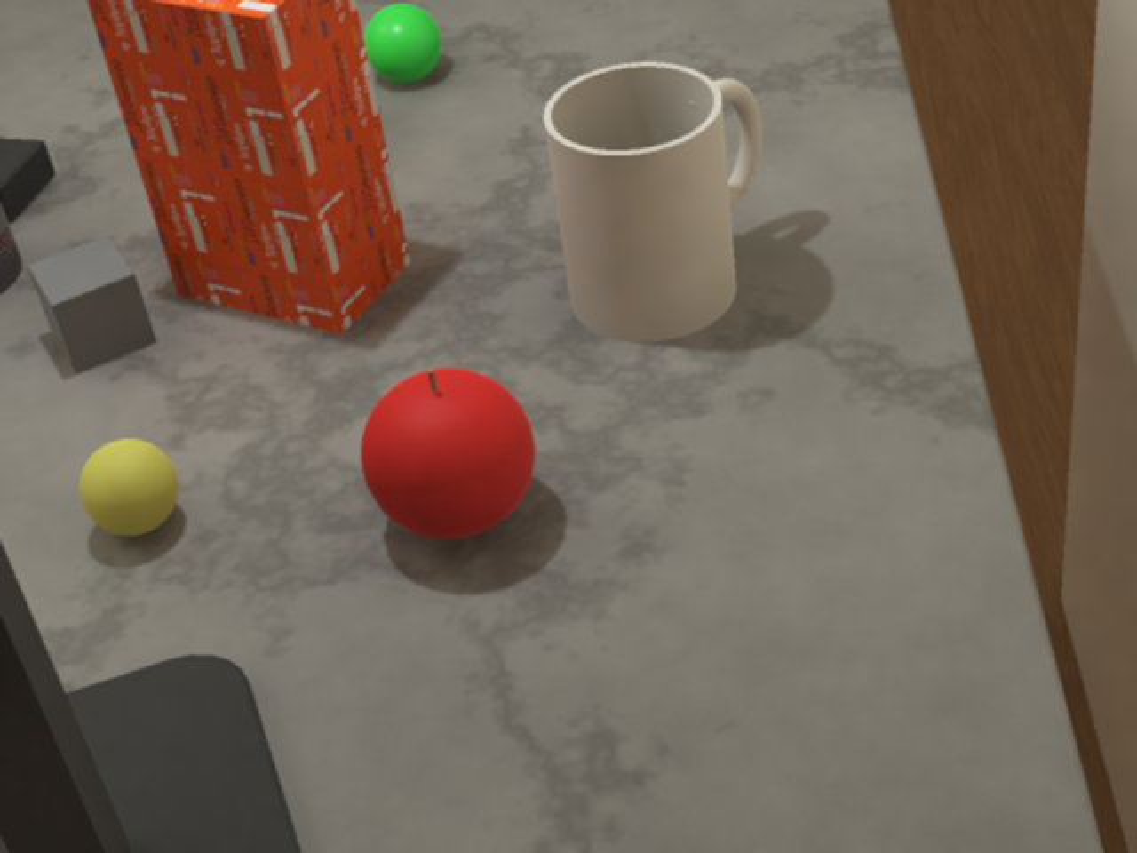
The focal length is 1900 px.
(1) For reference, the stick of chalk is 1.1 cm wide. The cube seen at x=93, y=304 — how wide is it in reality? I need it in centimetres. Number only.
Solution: 4.2
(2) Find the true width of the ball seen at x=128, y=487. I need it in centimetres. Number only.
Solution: 3.8
